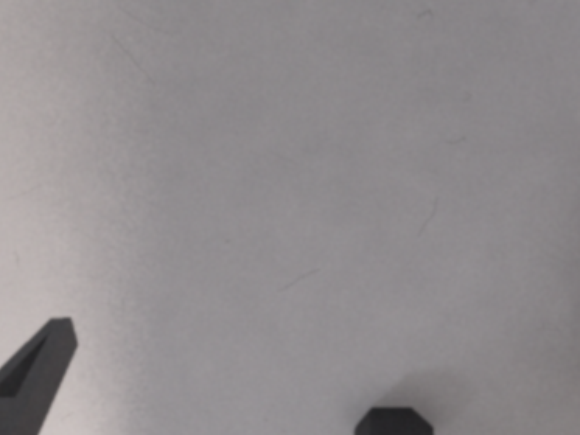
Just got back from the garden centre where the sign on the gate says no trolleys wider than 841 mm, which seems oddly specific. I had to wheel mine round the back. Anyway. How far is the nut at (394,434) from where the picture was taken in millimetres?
Depth: 187 mm.

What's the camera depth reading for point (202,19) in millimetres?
124 mm or so.

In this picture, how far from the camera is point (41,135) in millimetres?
Point (41,135) sits about 146 mm away.

